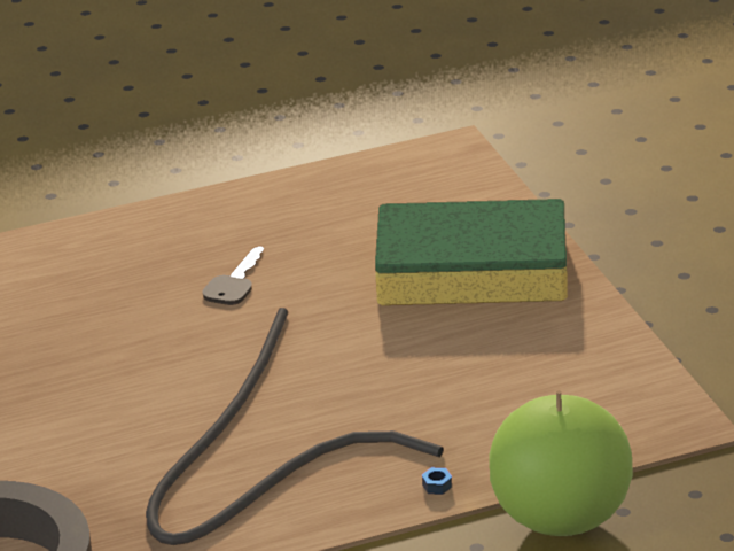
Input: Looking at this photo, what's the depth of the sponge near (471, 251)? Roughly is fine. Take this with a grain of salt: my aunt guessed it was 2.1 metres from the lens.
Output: Seen from the camera, the sponge near (471, 251) lies at a depth of 1.6 metres.
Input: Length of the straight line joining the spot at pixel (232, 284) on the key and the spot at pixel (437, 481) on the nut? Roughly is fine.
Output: Taking depth into account, the spot at pixel (232, 284) on the key and the spot at pixel (437, 481) on the nut are 0.2 metres apart.
